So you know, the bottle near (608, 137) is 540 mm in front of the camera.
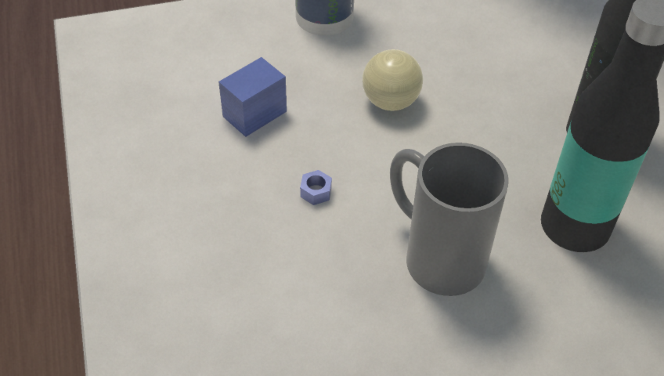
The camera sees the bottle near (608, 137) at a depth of 540 mm.
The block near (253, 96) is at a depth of 672 mm.
